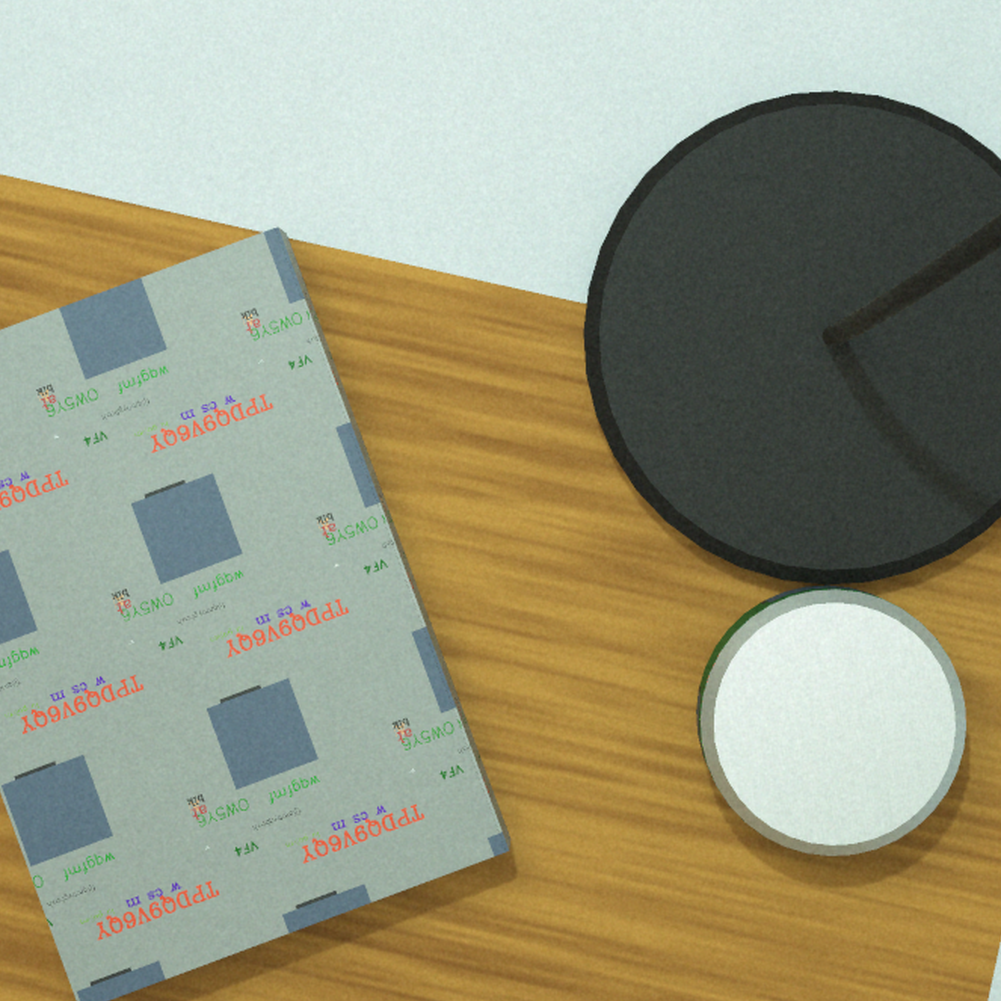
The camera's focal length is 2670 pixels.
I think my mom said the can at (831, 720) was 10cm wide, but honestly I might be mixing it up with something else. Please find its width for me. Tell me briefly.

For the can at (831, 720), the width is 9cm.

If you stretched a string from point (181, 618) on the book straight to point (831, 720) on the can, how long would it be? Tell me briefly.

Going straight from point (181, 618) on the book to point (831, 720) on the can covers 21cm.

